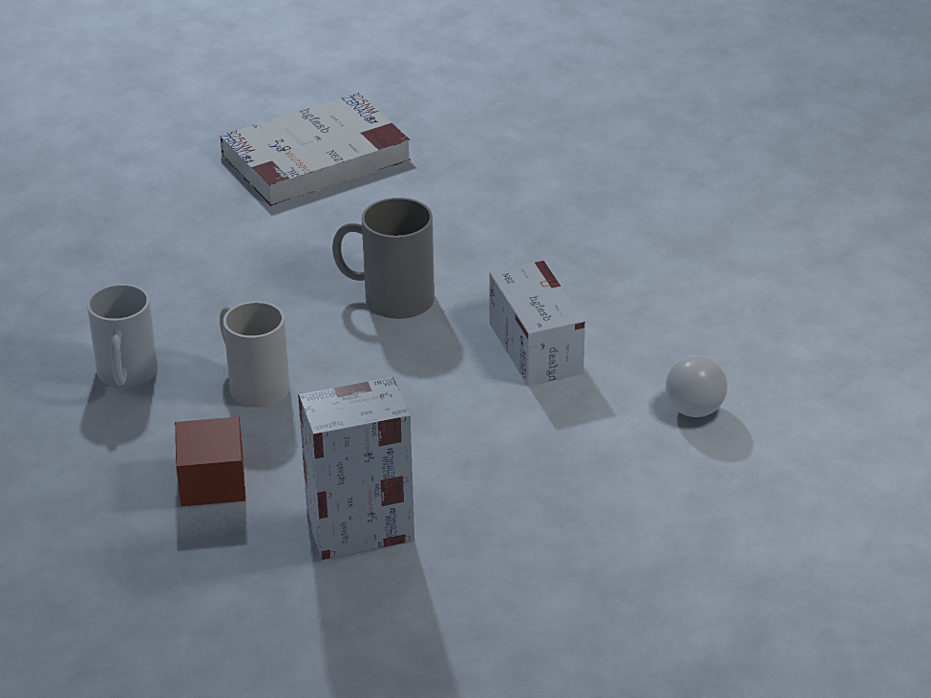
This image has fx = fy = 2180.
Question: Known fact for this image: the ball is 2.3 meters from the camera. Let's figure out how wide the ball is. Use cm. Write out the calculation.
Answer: Distance = 230.0 cm, as given
Edges: (666, 386), (727, 386)
Apparent size = 727 - 666 = 61 px
Physical size = distance × apparent size / focal length = 230.0 × 61 / 2180 = 6.4 cm
